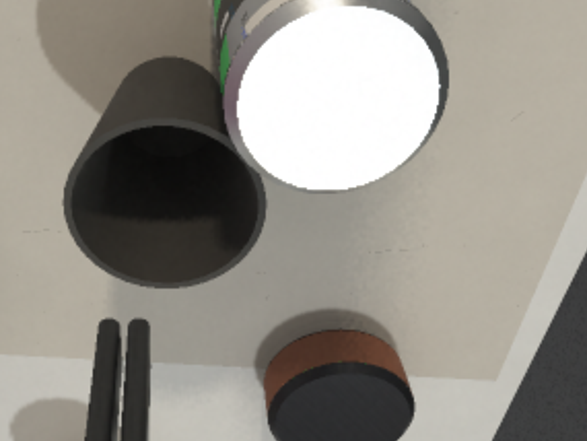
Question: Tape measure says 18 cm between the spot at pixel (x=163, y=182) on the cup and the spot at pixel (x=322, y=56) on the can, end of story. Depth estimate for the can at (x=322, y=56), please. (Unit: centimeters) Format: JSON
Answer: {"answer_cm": 24.3}

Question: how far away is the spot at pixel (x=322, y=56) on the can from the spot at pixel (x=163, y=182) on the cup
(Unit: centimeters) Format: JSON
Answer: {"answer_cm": 18}

